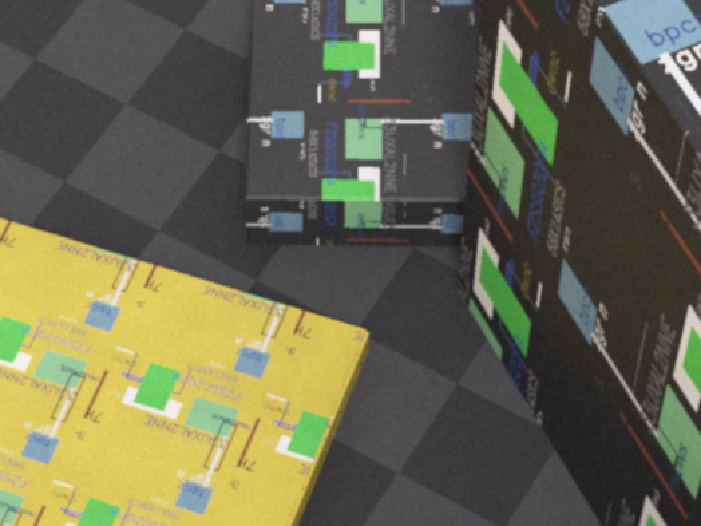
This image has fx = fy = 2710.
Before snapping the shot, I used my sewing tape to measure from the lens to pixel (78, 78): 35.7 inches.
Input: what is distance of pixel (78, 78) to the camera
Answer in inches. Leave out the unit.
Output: 35.7
